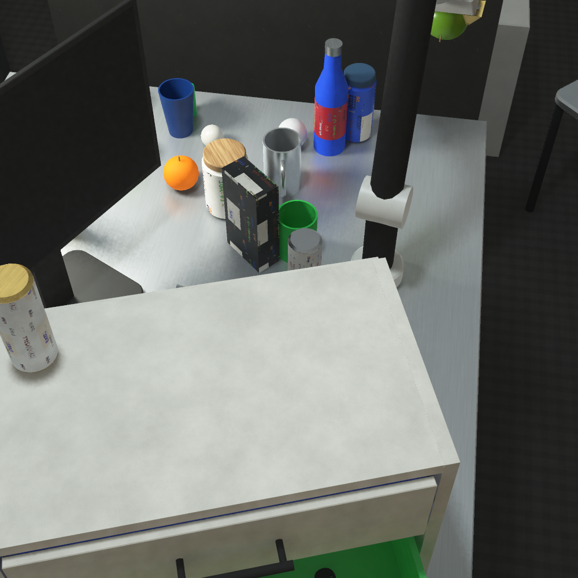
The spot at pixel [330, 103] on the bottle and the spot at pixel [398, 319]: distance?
It comes to 65 cm.
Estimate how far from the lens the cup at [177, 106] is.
Approximately 164.1 cm.
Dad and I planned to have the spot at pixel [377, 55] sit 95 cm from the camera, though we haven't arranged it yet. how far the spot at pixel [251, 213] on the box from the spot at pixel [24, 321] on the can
roughly 53.8 cm
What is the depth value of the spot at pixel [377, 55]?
I'd say 198.4 cm.
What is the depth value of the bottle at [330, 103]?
Depth: 158 cm.
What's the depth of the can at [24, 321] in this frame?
Somewhere near 92.8 cm.
